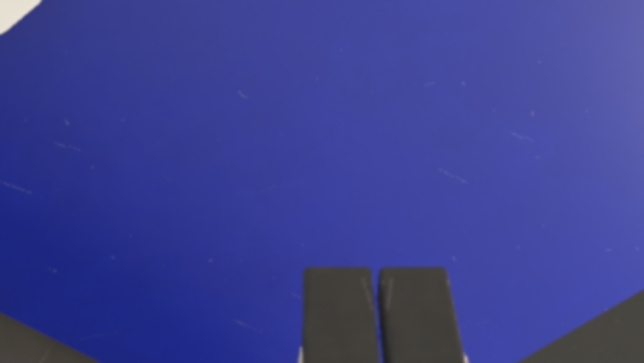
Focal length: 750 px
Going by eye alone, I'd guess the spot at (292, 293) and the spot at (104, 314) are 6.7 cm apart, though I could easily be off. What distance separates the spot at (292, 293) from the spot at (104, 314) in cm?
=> 12 cm.
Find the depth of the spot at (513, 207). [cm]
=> 43.4 cm.
